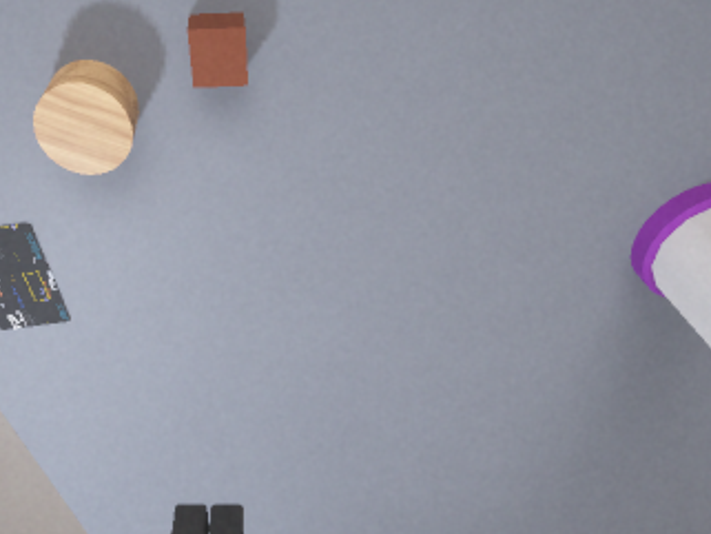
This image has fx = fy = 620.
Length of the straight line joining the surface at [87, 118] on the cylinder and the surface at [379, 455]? approx 16.1 in
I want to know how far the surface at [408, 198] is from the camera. Roughly 16.9 in from the viewpoint.
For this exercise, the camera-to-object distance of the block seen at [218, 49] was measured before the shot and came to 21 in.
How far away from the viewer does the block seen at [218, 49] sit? 21 in from the camera.
